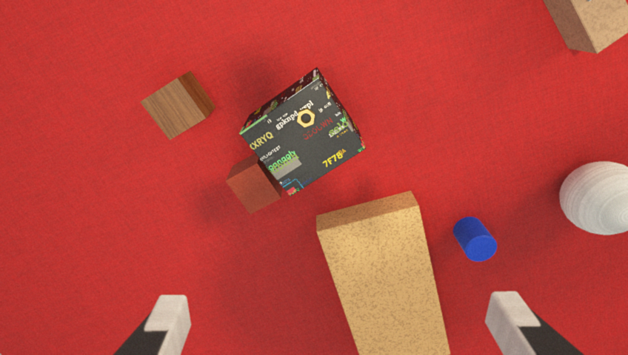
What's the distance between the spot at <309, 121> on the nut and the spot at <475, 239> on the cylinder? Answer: My estimate is 209 mm.
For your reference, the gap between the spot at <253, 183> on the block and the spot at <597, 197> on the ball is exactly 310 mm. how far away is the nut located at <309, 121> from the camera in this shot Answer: The camera is 310 mm from the nut located at <309, 121>.
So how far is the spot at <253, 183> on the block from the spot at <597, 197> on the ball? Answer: It's 310 mm.
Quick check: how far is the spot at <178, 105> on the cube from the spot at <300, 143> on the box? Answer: 108 mm
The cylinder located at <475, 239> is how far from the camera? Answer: The camera is 386 mm from the cylinder located at <475, 239>.
